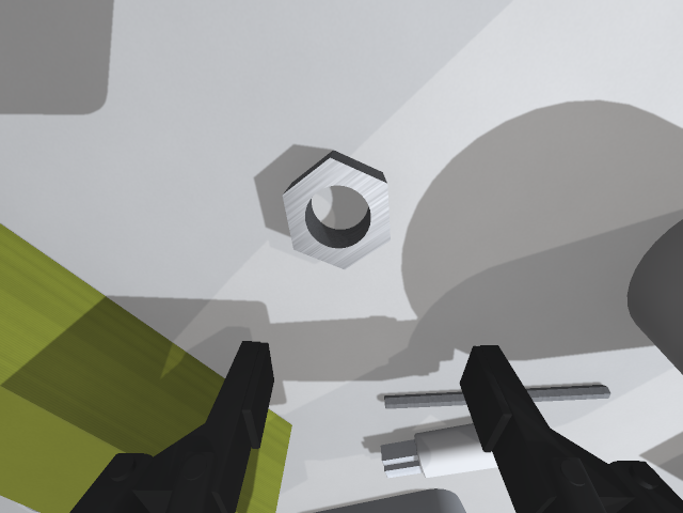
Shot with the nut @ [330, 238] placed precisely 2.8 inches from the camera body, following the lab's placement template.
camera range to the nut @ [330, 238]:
2.8 inches.
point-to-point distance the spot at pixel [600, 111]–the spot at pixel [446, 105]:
1.2 inches.
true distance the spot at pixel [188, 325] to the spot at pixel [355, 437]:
2.8 inches.
